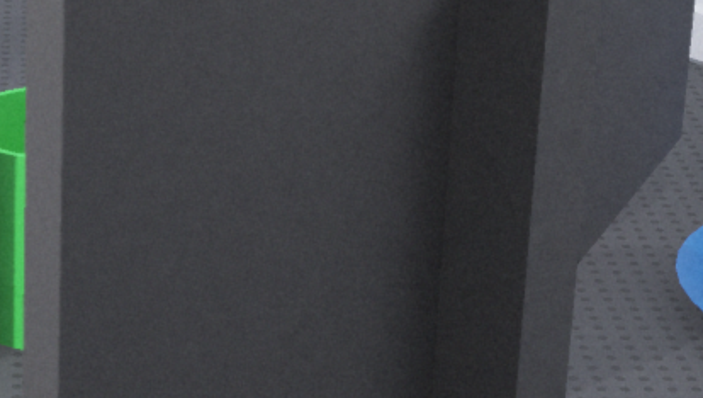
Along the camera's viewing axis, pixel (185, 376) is 61.4 centimeters out.
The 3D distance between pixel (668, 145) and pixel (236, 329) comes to 43.3 centimeters.
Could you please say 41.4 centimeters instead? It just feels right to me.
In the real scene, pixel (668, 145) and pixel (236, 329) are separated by 43.3 centimeters, point to point.
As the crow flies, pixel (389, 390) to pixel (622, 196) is 24.6 centimeters.
